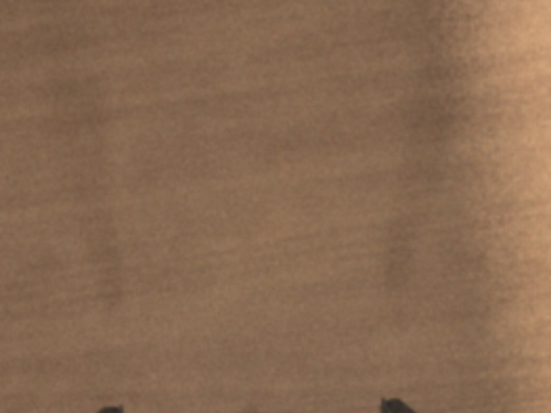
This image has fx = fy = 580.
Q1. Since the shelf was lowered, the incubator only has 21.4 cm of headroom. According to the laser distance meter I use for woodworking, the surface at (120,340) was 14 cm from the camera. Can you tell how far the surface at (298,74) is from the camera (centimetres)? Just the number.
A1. 13

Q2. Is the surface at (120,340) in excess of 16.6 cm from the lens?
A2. Nope

